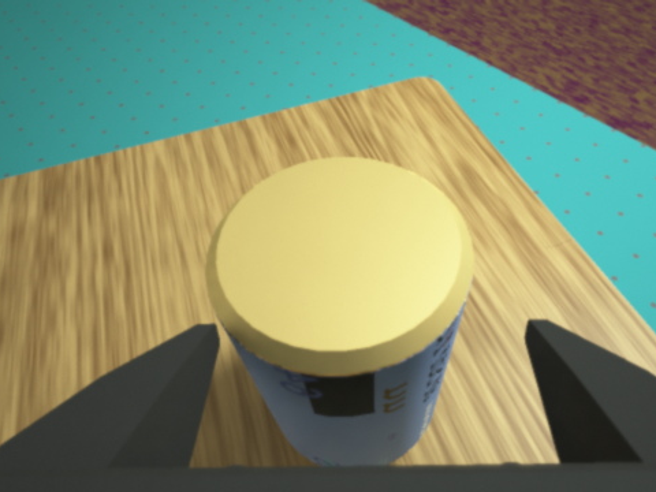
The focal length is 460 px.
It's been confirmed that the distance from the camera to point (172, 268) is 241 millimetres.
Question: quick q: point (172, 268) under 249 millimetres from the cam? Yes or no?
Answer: Yes

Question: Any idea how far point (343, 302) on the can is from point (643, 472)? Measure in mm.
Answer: Approx. 67 millimetres

